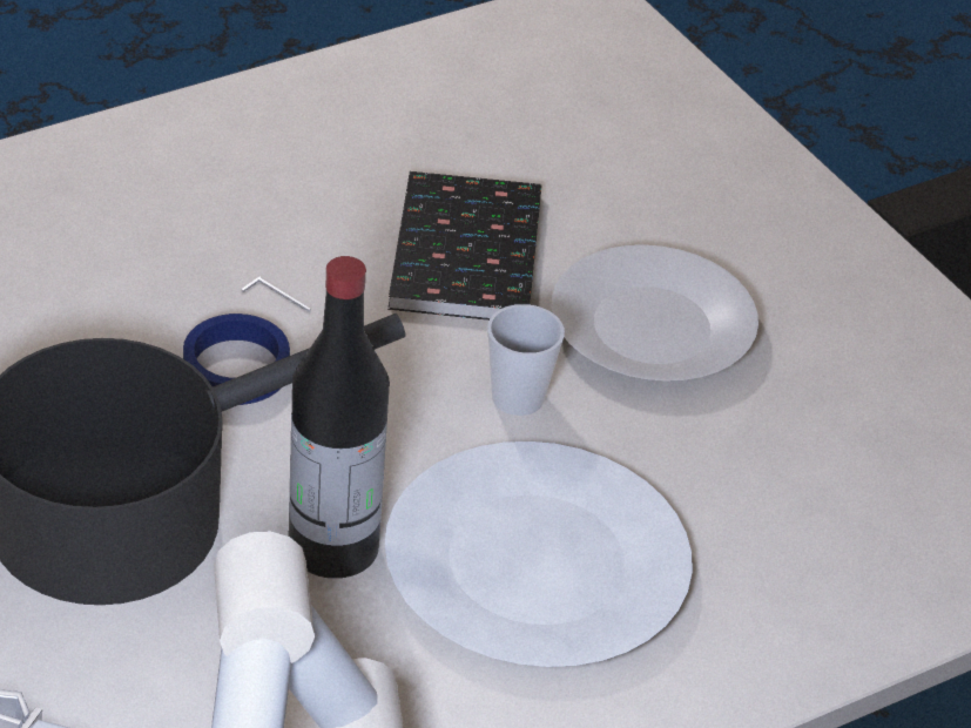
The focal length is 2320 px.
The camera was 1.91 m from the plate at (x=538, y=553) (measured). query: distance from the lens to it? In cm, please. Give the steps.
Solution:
Depth = 191.0 cm (from the question)
So the depth is 191.0 cm.
